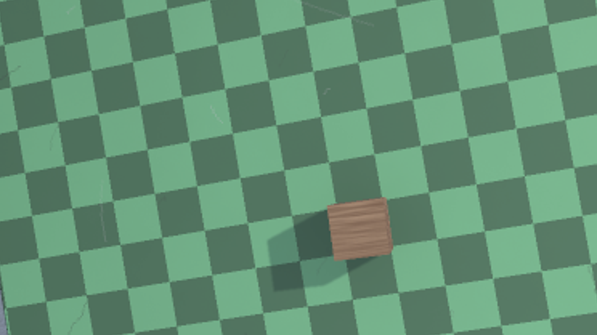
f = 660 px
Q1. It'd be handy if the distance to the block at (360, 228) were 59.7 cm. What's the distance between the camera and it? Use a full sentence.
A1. The distance from the camera to the block at (360, 228) is 24.8 cm.

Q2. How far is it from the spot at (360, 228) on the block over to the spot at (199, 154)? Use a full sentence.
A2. The distance from the spot at (360, 228) on the block to the spot at (199, 154) is 8 cm.

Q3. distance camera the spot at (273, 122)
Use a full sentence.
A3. The z-distance from the camera to the spot at (273, 122) is 27.8 cm.

